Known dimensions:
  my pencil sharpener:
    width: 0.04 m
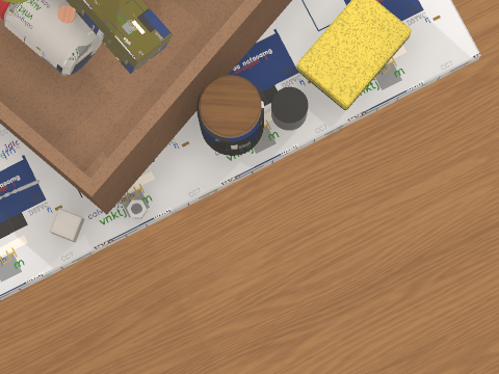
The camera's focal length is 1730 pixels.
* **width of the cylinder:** 0.04 m
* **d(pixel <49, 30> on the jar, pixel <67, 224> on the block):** 0.21 m
